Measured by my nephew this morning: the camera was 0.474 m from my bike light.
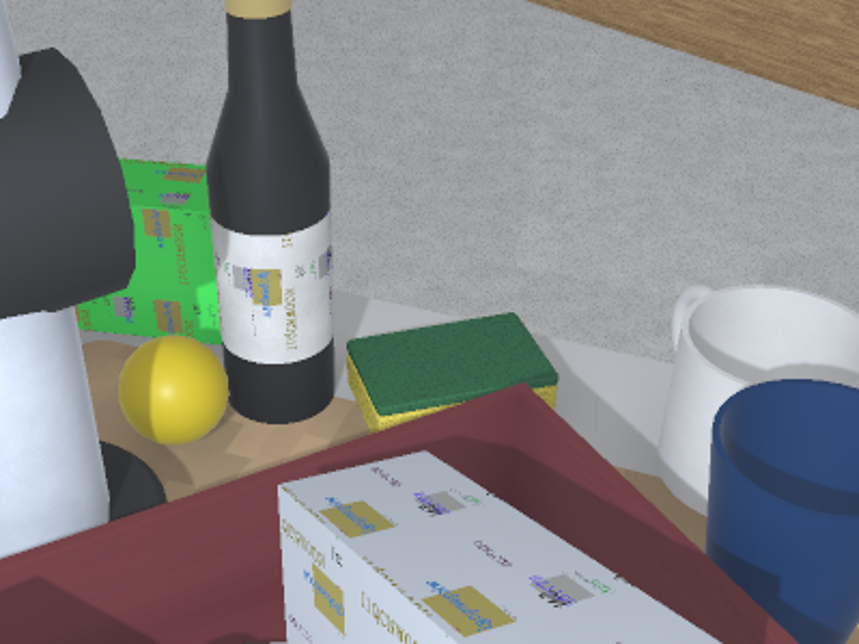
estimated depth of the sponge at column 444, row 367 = 0.633 m.
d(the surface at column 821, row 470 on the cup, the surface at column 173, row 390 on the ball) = 0.299 m.
